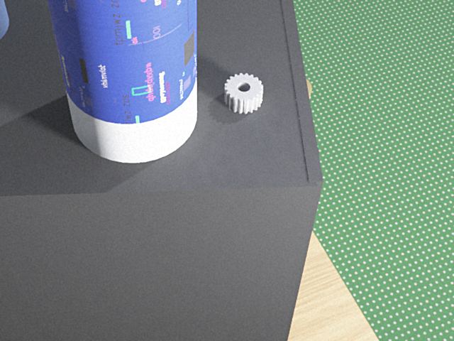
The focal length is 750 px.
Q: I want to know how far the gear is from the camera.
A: 53.4 cm.
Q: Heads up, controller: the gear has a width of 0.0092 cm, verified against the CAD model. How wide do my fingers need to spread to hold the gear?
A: It looks closer to 2.7 cm, so I'd double-check that 0.0092 cm.
